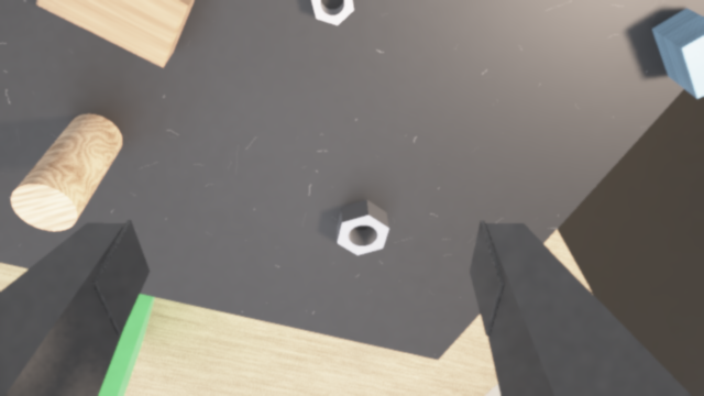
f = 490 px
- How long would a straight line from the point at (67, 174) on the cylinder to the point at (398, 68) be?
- 0.182 m
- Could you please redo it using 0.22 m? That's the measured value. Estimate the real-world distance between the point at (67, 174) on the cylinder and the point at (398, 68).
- 0.22 m
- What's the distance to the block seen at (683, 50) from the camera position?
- 0.295 m
